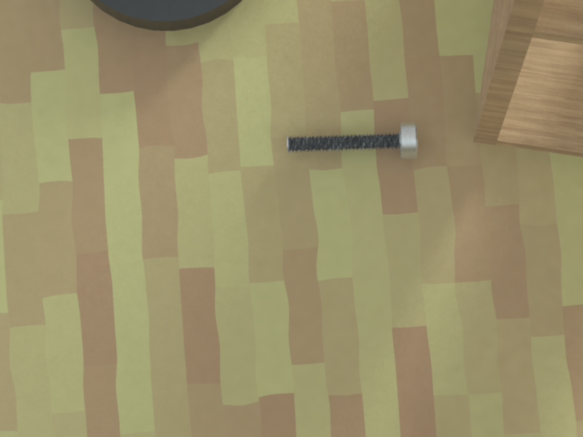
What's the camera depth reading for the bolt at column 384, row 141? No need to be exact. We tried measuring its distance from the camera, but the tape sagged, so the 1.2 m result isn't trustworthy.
1.4 m

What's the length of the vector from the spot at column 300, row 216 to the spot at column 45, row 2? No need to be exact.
0.2 m

